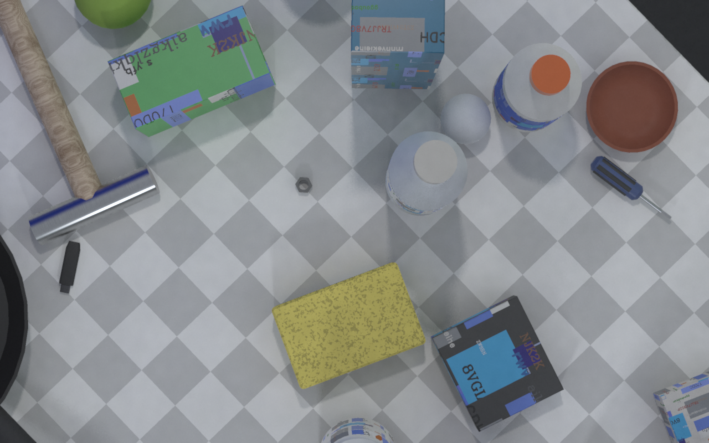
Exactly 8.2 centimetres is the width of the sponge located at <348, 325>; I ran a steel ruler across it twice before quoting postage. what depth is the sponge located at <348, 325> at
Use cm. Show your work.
Real span ~ 8.2 cm (from the question)
Endpoints: (333, 284), (363, 366)
Apparent span = sqrt((363 - 333)**2 + (366 - 284)**2) = 87 px
Focal length ~ 1350 px
Depth = focal length * real span / apparent span = 1350 * 8.2 / 87 = 127.2 cm
